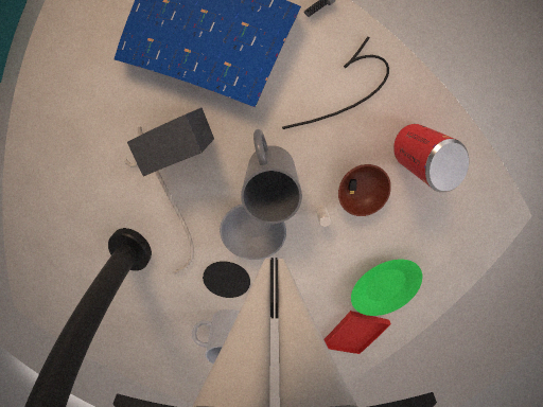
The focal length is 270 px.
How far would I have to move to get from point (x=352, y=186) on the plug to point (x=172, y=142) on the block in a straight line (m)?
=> 0.271 m
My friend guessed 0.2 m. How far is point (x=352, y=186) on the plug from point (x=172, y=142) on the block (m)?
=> 0.271 m
